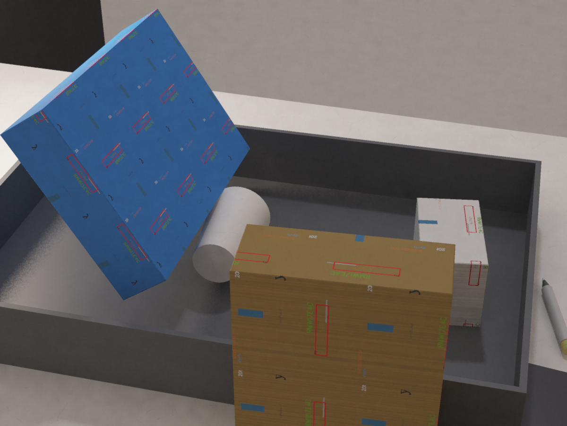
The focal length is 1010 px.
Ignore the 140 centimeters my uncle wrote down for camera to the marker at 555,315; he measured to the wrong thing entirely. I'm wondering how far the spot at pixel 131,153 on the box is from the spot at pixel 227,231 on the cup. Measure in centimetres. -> Around 14 centimeters.
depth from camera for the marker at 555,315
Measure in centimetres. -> Around 105.2 centimeters.
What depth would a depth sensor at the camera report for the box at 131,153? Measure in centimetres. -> Around 101.3 centimeters.
